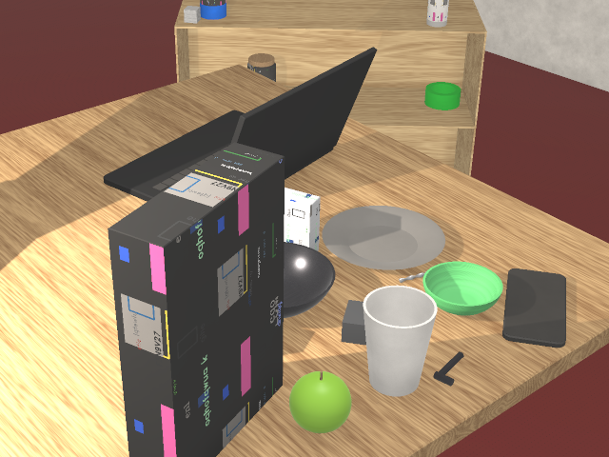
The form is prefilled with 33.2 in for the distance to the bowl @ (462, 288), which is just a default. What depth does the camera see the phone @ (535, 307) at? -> 49.3 in
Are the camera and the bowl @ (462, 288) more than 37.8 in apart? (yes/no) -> yes
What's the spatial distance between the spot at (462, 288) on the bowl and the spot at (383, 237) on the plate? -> 6 in
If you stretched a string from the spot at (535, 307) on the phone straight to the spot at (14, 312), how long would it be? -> 24.9 in
